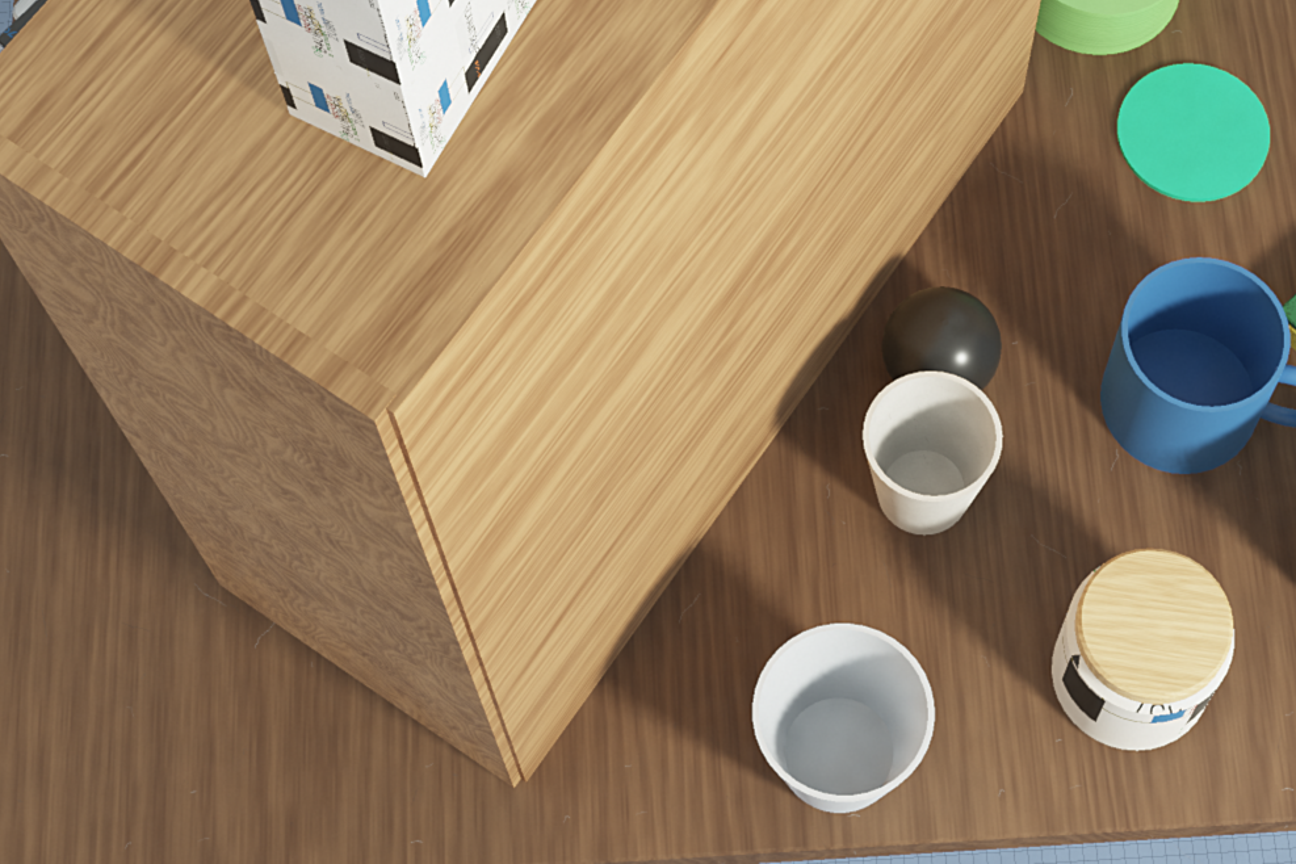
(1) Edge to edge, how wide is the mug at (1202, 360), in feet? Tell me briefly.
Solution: Something like 0.4 ft.
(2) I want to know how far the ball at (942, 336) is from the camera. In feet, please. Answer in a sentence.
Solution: That's 4.6 ft.
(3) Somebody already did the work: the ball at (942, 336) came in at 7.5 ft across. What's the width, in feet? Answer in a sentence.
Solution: It looks closer to 0.2 ft, so I'd double-check that 7.5 ft.
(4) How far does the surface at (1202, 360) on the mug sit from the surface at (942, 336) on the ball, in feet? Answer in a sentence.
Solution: The distance is about 0.5 ft.
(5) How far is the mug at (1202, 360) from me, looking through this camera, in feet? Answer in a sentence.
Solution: It's roughly 4.8 ft from the lens.
